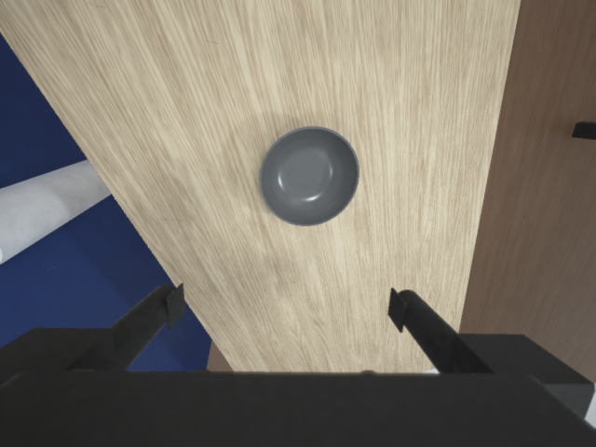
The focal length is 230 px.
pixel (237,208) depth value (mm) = 354
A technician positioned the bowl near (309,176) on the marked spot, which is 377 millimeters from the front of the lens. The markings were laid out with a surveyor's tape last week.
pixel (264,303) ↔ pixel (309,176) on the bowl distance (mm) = 292
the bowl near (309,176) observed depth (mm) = 377
